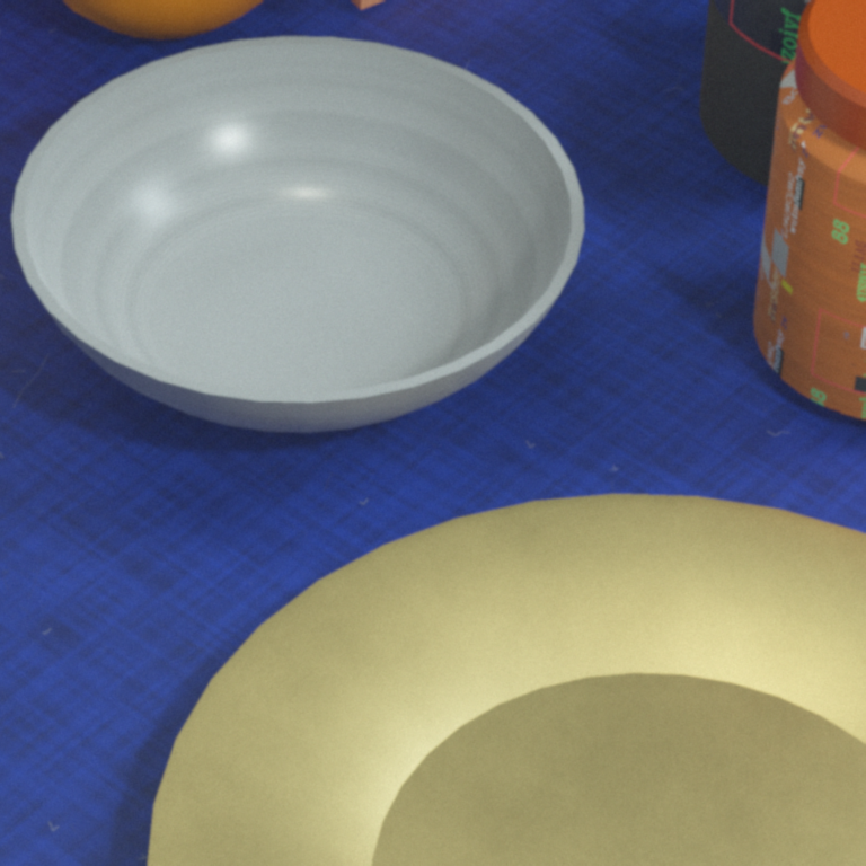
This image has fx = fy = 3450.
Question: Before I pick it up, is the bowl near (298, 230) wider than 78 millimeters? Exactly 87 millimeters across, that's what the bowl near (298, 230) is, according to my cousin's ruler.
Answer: Yes.

